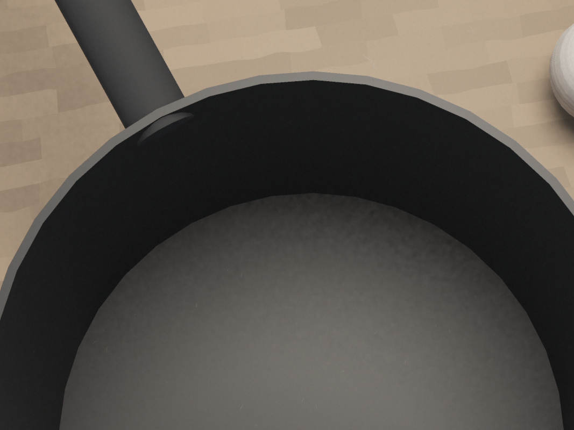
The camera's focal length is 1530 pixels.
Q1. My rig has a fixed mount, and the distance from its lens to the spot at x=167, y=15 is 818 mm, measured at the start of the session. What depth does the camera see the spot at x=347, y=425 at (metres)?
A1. Seen from the camera, the spot at x=347, y=425 lies at a depth of 0.748 m.

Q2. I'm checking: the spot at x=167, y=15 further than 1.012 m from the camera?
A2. no

